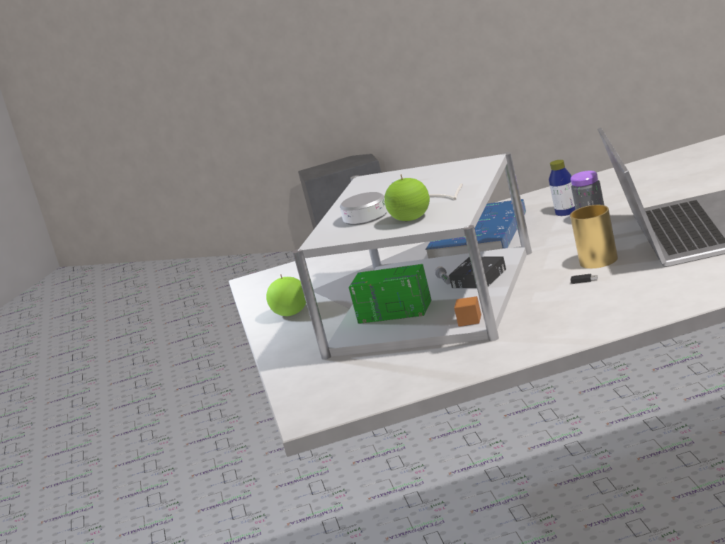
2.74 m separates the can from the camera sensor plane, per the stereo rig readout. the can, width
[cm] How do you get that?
Distance ≈ 274.0 cm (your figure)
Edges: (341, 214), (383, 203)
Apparent size = √((383 − 341)² + (214 − 203)²) = 43 px
Focal length ≈ 1410 px
True size = distance × apparent size ÷ focal length = 274.0 × 43 ÷ 1410 = 8.4 cm
